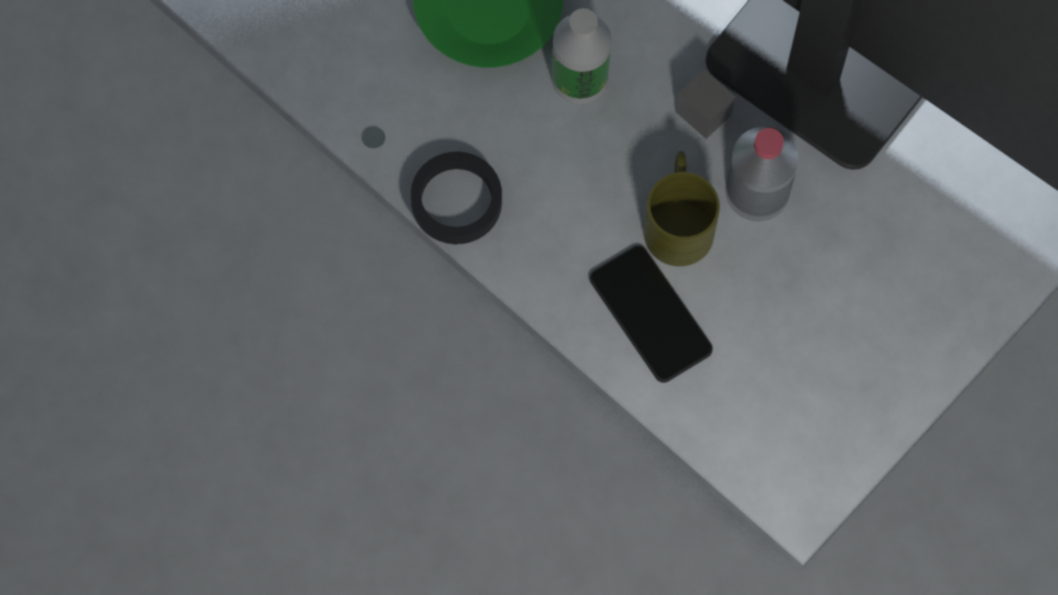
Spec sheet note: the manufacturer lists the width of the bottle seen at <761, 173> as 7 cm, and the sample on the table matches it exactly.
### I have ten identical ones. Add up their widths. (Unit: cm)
70 cm

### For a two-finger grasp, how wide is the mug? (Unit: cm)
8 cm

